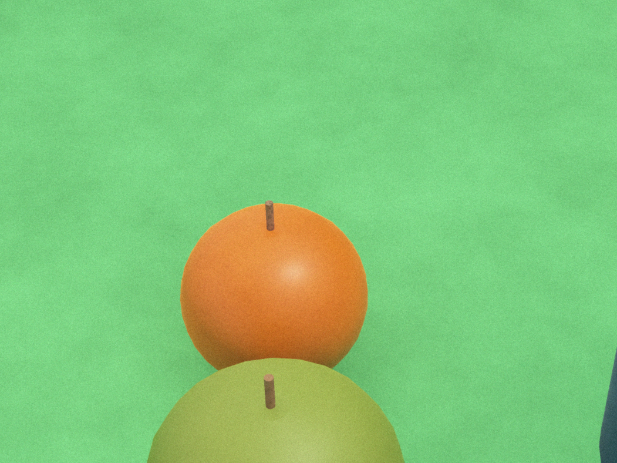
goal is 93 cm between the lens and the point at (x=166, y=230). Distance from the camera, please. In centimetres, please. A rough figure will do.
47 cm.
